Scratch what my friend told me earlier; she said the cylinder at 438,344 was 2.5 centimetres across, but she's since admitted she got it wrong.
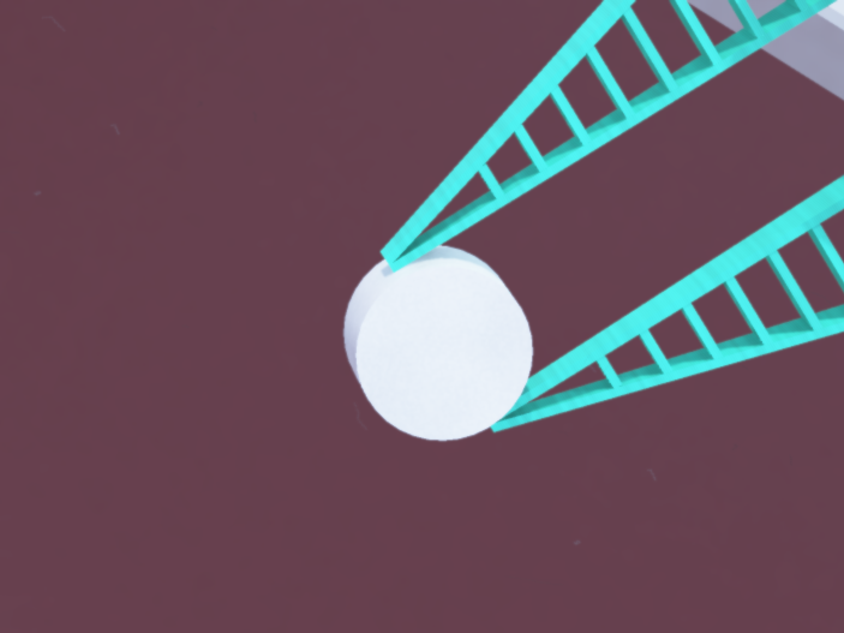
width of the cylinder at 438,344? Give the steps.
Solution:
Distance from the camera ≈ 87.9 cm
Endpoints: (359, 382), (517, 303)
Span in the image = √((517 − 359)² + (382 − 303)²) = 177 px
Focal length ≈ 4830 px
True span = distance from the camera × span in the image ÷ focal length = 87.9 × 177 ÷ 4830 = 3.2 cm
